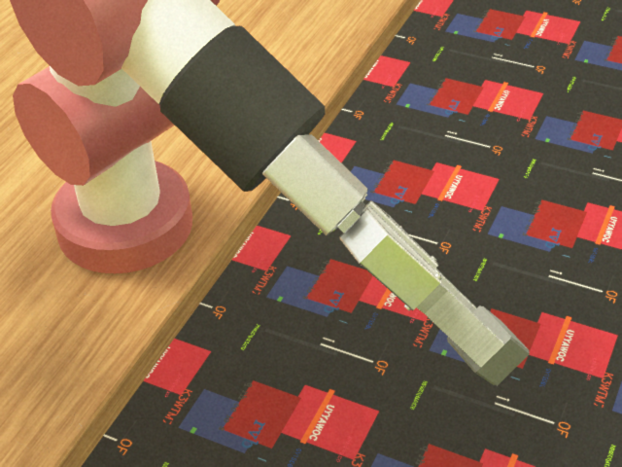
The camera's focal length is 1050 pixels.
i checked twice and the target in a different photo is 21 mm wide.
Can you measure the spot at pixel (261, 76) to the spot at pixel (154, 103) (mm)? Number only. 205
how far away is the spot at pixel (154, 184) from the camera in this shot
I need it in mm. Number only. 851
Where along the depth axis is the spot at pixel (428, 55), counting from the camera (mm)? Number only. 2396
